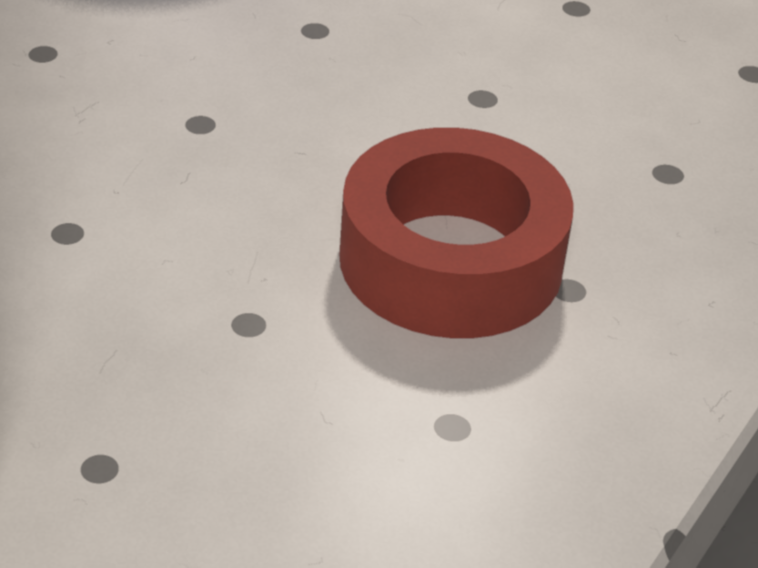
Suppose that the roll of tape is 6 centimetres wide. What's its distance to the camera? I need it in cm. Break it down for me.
Physical size = 6.0 cm (your figure)
Opposite edges: (342, 221), (568, 244)
Size in pixels = sqrt((568 - 342)^2 + (244 - 221)^2) = 227 px
Focal length: about 1740 px
Depth = focal length * physical size / size in pixels = 1740 * 6.0 / 227 = 46.0 cm
